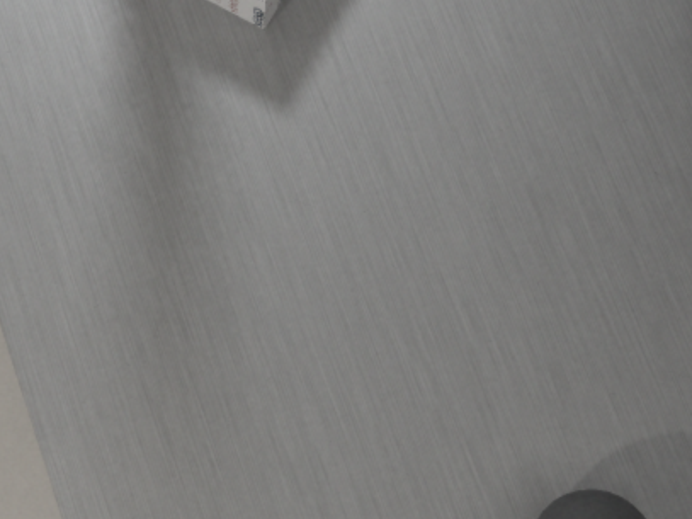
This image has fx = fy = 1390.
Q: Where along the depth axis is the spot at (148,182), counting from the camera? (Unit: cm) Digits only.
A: 82.1
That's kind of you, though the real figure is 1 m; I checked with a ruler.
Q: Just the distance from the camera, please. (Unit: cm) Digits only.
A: 100
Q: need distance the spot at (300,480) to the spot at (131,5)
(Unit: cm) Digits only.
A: 36.9
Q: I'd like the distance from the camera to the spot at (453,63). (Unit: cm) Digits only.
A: 103.4
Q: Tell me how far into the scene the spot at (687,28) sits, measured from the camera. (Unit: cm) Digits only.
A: 105.2
